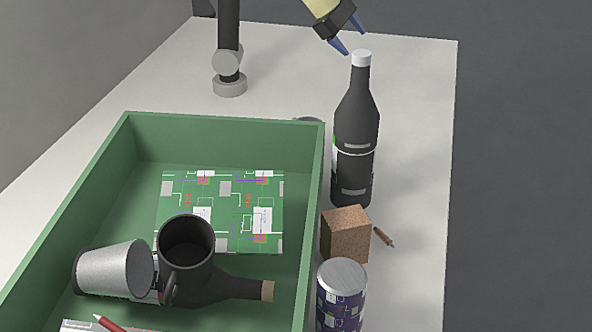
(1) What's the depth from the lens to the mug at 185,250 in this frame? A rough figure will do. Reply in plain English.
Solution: Somewhere near 79 cm.
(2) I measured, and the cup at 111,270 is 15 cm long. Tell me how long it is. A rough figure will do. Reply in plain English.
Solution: Using the given value, 15 cm.
